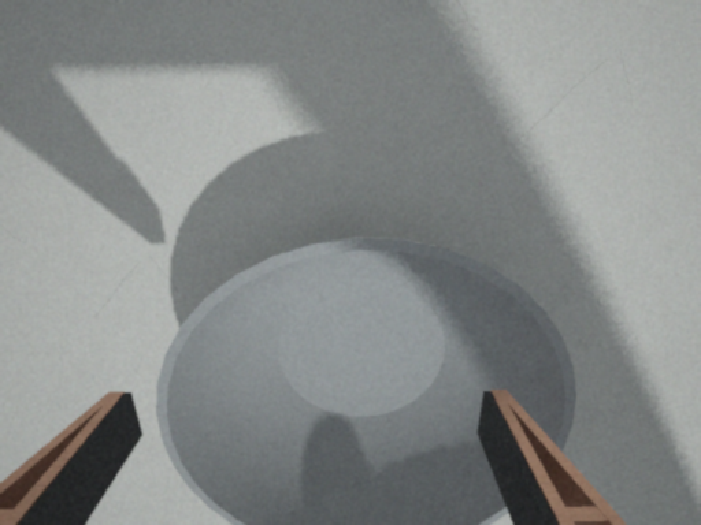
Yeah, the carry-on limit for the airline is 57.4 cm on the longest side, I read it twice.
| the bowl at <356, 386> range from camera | 15.7 cm. |
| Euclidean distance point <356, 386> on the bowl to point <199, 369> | 6.5 cm. |
